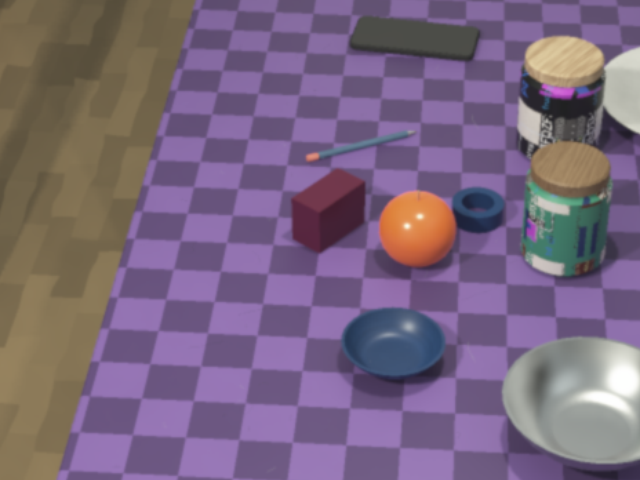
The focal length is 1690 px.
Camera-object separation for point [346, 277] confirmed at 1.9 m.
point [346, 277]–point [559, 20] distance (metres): 0.7
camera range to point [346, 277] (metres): 1.9
